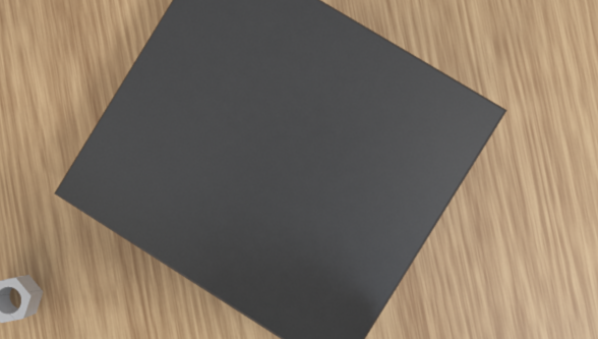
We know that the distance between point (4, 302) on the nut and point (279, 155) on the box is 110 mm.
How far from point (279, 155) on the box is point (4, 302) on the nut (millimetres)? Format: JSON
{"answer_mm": 110}
